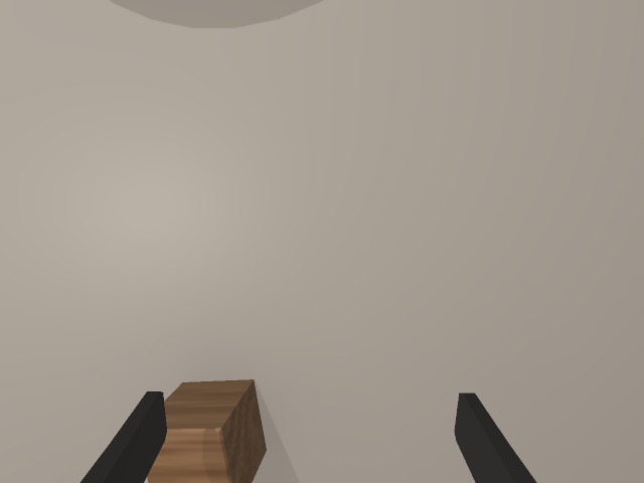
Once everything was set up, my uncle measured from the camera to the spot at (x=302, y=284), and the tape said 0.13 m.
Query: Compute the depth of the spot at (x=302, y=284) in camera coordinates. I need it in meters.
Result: 0.13 m
